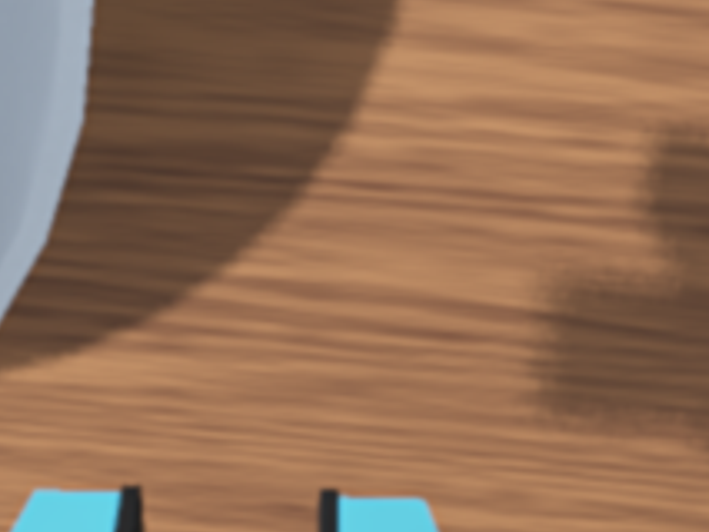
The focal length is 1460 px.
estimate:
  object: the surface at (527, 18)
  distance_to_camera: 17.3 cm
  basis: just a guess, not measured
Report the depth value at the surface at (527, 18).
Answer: around 21.7 cm
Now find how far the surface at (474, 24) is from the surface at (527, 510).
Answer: around 10.6 cm
